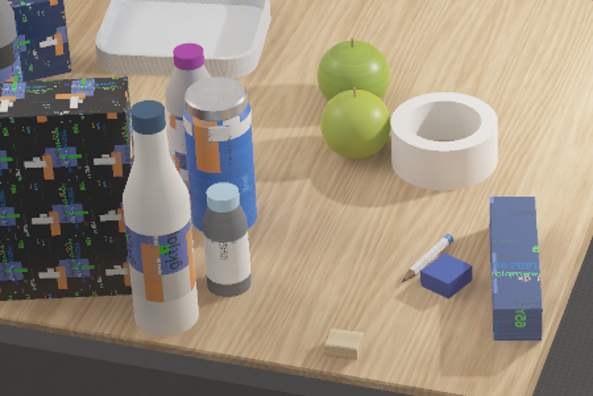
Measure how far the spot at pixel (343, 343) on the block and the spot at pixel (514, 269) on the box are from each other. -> ~0.18 metres
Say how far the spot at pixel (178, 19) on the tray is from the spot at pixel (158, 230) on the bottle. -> ~0.58 metres
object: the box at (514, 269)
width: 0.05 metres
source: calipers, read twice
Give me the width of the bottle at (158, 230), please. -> ~0.06 metres
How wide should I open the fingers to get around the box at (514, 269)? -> 0.05 metres
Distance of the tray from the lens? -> ~2.88 metres
